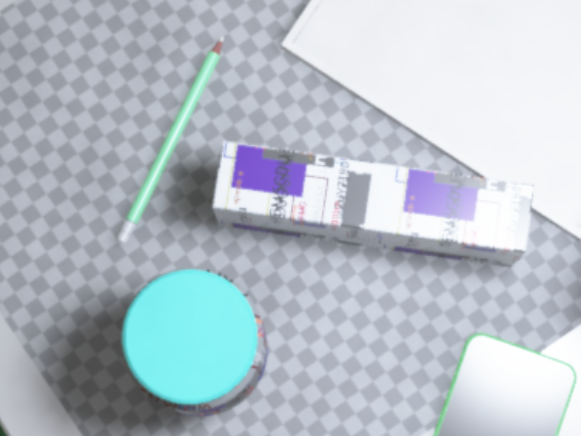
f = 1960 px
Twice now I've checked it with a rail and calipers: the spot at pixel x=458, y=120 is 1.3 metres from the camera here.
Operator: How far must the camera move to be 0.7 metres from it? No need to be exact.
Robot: 0.6 metres
